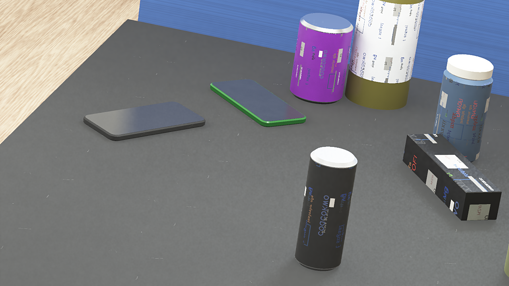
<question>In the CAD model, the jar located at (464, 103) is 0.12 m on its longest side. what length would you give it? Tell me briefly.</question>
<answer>It's 0.12 m long.</answer>
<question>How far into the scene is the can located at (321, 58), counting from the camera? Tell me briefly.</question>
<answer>It's 2.69 m away.</answer>
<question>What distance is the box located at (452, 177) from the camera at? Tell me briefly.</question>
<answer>The camera is 2.43 m from the box located at (452, 177).</answer>
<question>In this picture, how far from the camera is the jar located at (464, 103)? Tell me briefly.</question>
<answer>2.54 m from the camera.</answer>
